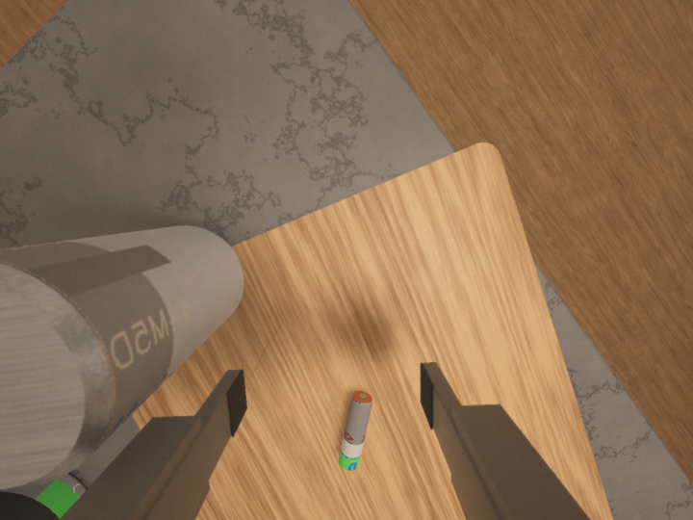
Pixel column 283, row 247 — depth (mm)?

196 mm

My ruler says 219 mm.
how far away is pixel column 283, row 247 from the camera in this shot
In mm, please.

219 mm

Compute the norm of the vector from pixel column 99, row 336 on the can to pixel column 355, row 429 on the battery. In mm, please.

186 mm

